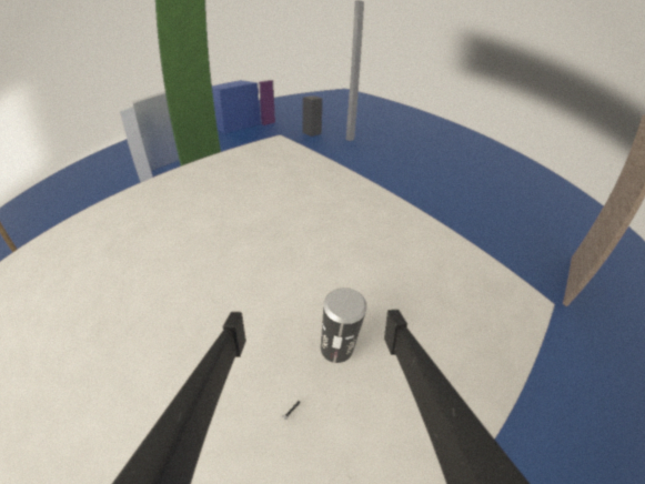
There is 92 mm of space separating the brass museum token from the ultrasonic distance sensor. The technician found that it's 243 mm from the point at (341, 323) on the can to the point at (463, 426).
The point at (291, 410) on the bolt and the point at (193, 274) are 333 mm apart.
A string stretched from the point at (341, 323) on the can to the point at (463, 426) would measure 243 mm.
